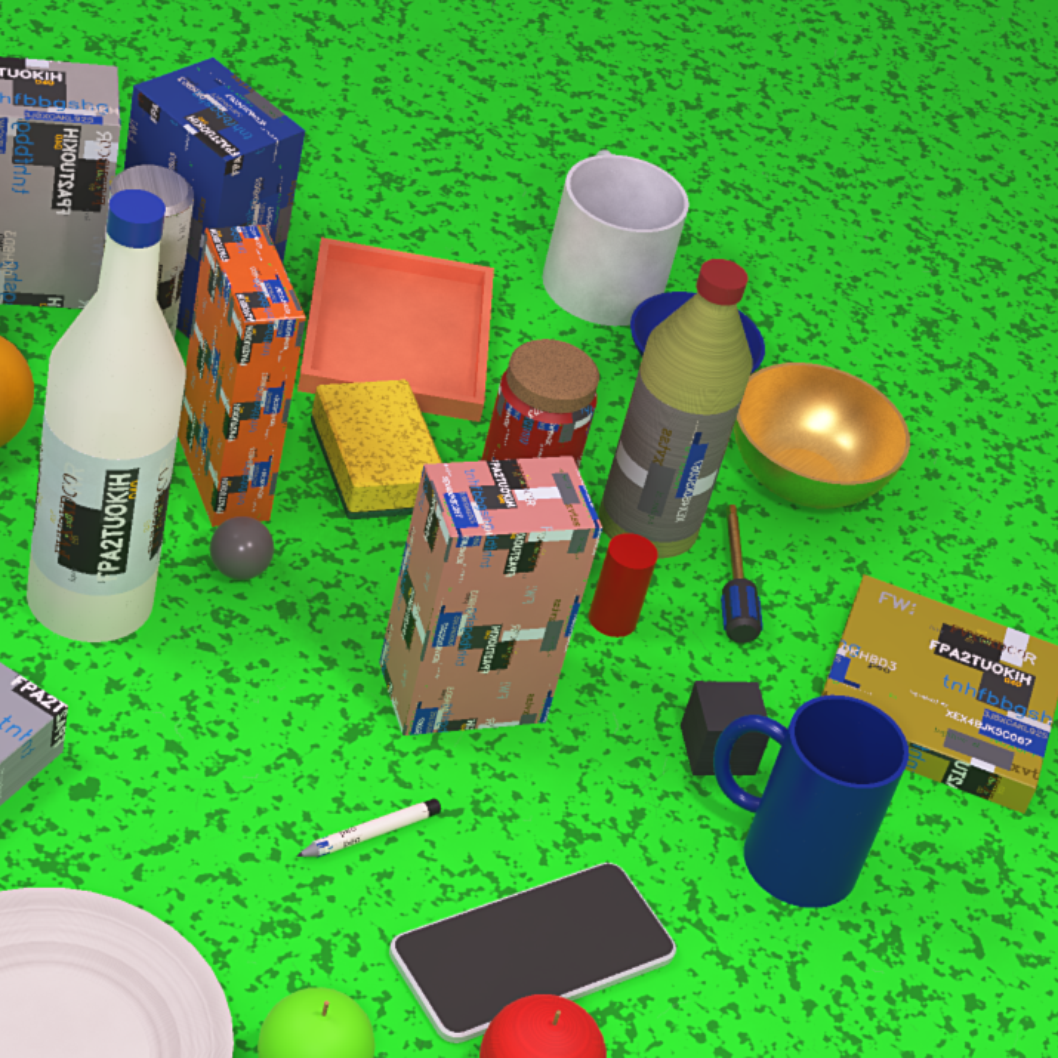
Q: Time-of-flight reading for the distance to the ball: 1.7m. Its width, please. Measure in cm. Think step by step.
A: Depth = 170.0 cm (your figure)
Opposite edges: (210, 548), (273, 548)
Apparent size = 273 − 210 = 63 px
Focal length ≈ 2710 px
True size = depth × apparent size / focal length = 170.0 × 63 / 2710 = 4.0 cm
